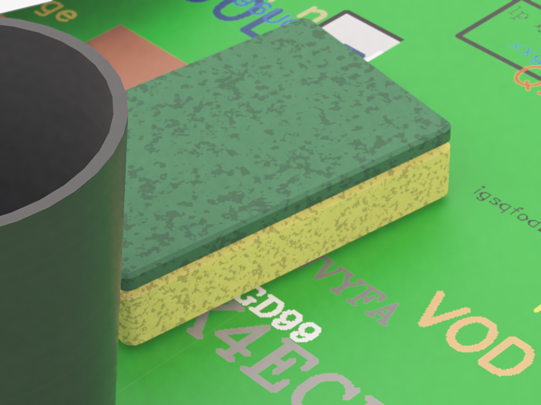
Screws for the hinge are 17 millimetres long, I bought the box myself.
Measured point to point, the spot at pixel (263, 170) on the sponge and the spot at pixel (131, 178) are 35 millimetres apart.
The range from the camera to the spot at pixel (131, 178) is 481 millimetres.
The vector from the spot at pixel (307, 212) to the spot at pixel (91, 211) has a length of 129 millimetres.
